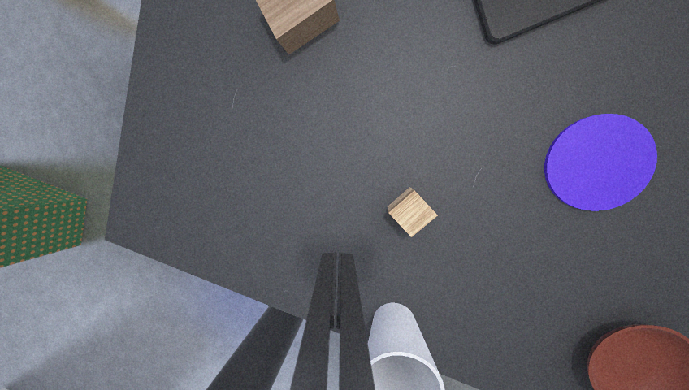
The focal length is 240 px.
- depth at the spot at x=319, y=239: 270 mm
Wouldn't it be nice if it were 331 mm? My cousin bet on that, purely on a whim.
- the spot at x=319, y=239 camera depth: 270 mm
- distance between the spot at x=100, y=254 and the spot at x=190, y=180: 1384 mm
